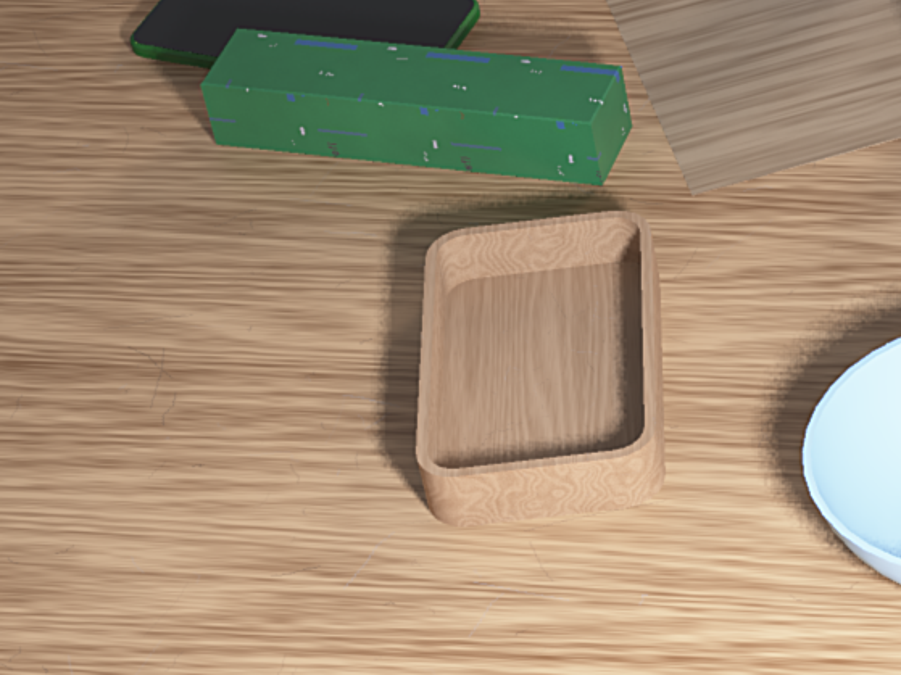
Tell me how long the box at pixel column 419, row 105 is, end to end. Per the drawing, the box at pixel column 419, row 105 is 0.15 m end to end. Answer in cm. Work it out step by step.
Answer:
Real size ≈ 15.0 cm (your figure)
No estimate is needed, so the answer is 15.0 cm.
